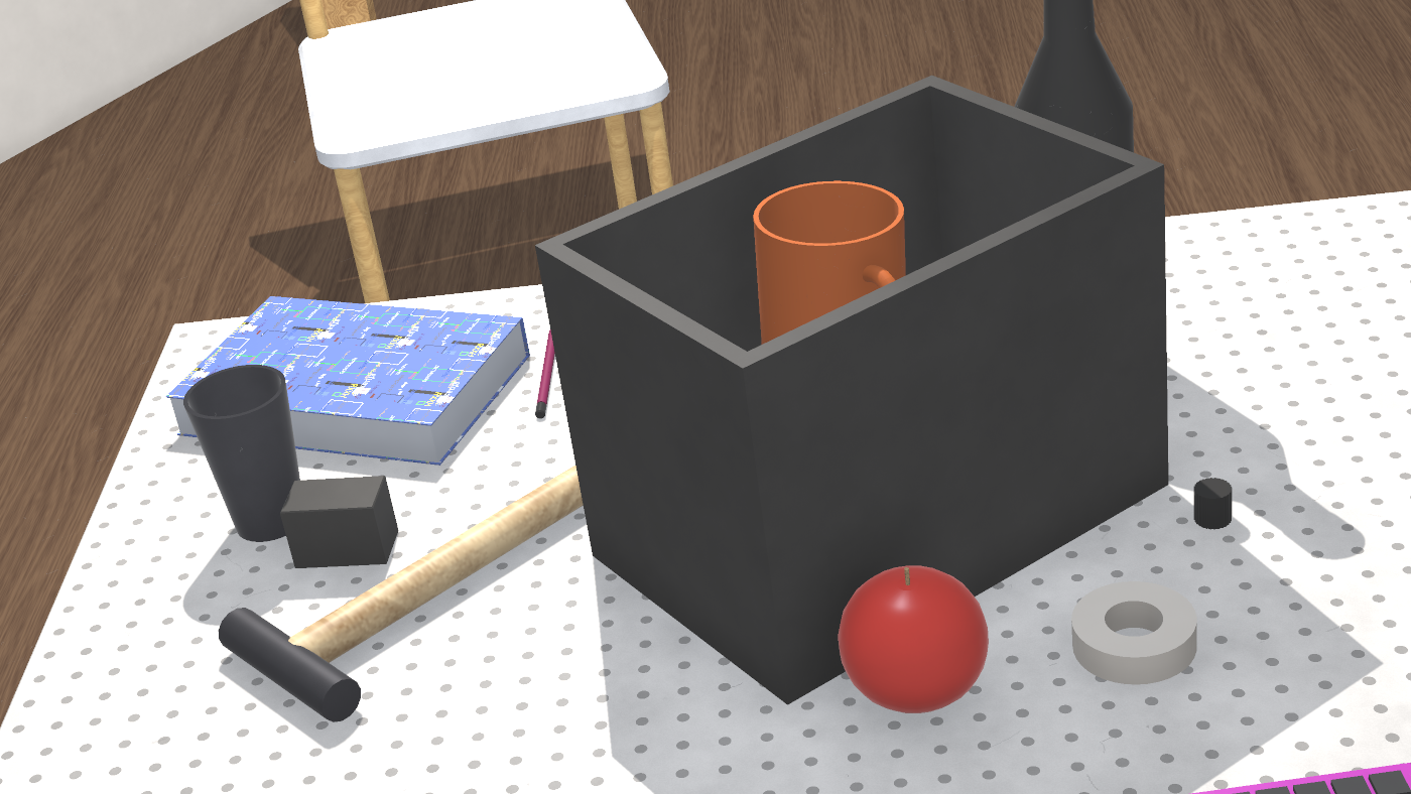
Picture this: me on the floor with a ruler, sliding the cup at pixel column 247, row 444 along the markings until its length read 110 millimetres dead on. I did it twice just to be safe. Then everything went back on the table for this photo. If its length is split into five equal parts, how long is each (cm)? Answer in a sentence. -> That would be 2.2 cm.
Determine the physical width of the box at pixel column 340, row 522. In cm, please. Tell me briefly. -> 6.8 cm wide.
